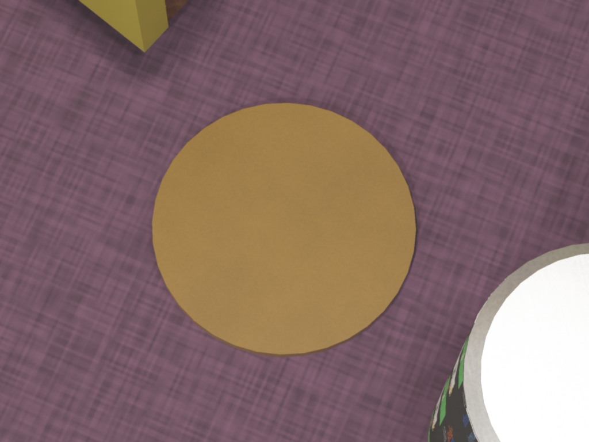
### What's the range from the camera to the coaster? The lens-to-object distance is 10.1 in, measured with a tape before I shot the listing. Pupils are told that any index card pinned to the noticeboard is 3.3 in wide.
The camera is 10.1 in from the coaster.

